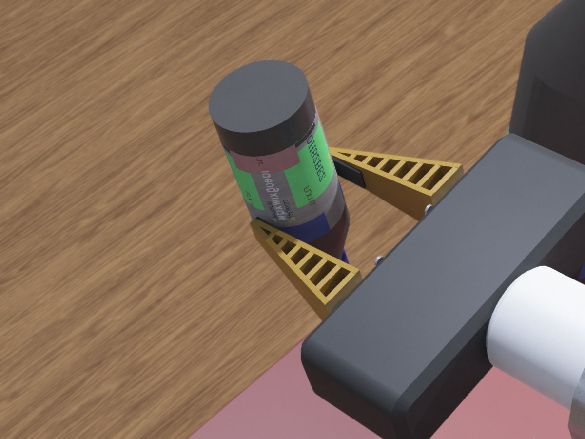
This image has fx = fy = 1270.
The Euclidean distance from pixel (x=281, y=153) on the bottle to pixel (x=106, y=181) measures 152 cm.
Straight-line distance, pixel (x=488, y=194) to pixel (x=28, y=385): 136.1 cm.
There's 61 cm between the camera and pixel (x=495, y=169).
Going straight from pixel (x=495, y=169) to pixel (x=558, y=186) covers 3.3 cm.
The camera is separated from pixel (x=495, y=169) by 61 cm.
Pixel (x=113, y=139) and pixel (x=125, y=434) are 61 cm apart.
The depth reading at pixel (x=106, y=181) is 224.3 cm.
